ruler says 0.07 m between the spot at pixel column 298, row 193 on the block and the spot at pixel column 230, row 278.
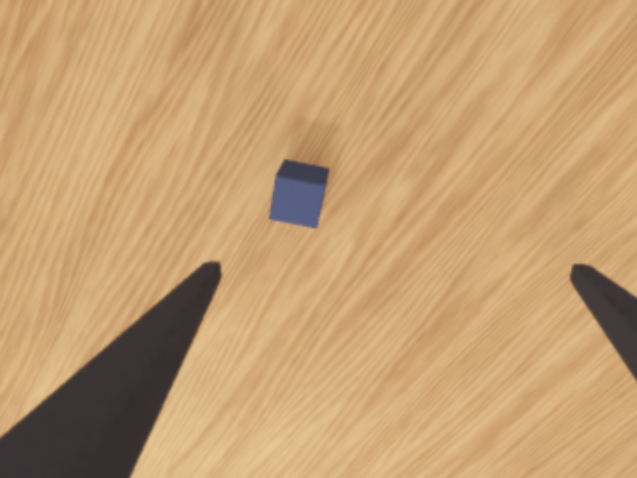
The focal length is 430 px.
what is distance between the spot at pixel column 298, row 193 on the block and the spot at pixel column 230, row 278 0.07 m
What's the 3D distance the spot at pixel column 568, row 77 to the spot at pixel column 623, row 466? 0.24 m
